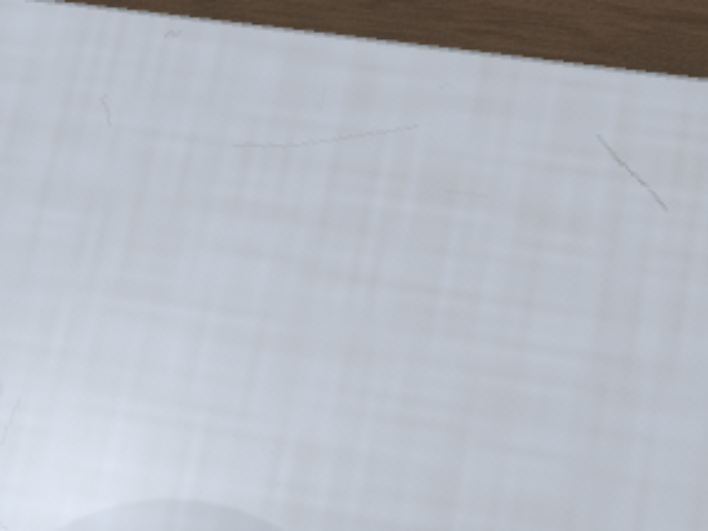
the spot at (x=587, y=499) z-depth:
0.275 meters
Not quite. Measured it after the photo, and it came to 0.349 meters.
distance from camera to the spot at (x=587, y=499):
0.349 meters
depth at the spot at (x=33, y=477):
0.369 meters
